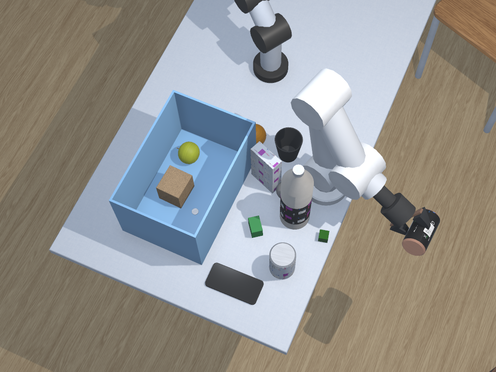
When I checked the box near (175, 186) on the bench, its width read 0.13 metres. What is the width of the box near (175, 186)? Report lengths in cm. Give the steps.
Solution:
Physical size = 13.0 cm (your figure)
So the width is 13.0 cm.
